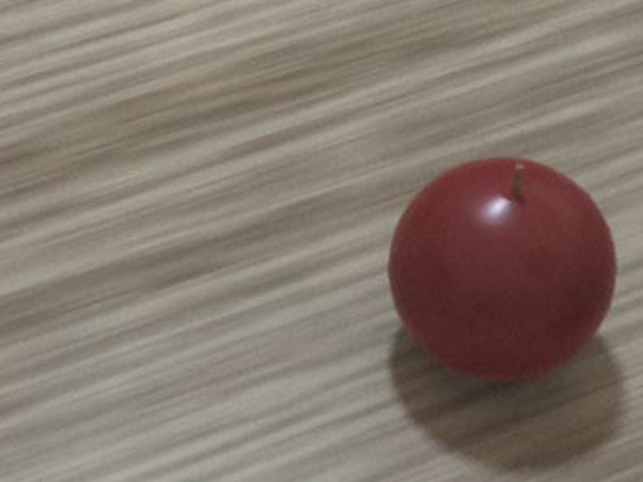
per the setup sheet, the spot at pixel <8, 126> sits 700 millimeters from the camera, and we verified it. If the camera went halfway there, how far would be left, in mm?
Going by the figure you gave, it's 350 millimeters.

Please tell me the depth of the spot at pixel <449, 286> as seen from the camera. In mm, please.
Along the camera's viewing axis, the spot at pixel <449, 286> is 607 millimeters out.

